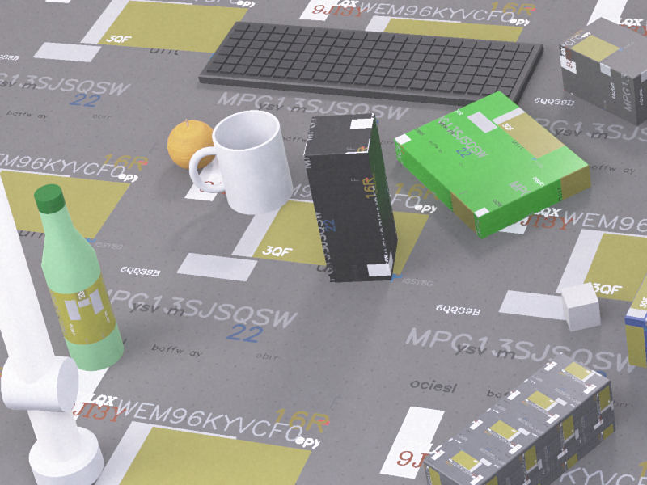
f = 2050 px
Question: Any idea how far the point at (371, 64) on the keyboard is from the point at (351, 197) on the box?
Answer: 0.43 m

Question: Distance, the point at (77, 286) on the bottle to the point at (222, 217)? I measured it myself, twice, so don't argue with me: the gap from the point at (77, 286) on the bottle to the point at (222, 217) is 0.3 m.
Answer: 0.3 m

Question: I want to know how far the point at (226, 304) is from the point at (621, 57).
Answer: 0.56 m

